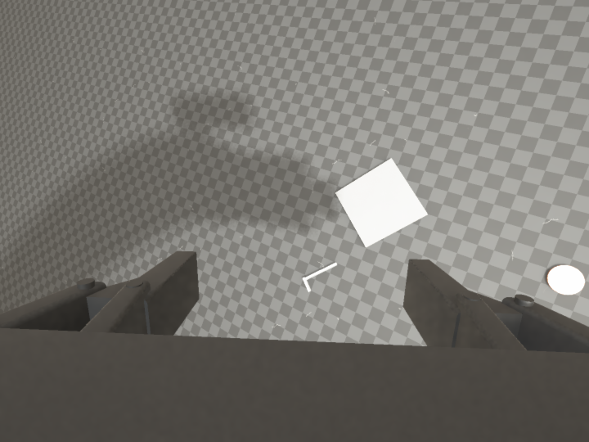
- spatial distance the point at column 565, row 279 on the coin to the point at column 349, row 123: 203 mm.
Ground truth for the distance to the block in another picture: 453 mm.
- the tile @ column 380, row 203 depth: 256 mm.
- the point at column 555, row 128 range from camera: 216 mm.
